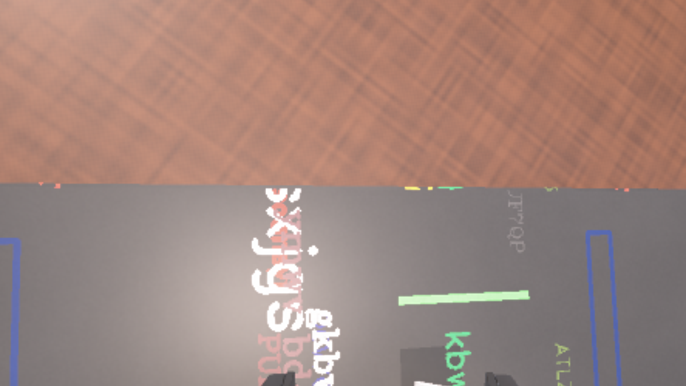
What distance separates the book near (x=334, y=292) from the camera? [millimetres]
139mm.
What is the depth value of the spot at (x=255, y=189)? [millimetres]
139mm.
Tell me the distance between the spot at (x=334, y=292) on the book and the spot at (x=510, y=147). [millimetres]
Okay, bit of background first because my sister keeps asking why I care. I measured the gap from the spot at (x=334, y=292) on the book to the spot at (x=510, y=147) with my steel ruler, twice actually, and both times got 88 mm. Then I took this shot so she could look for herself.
88mm.
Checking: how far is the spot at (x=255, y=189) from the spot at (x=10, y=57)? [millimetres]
83mm.
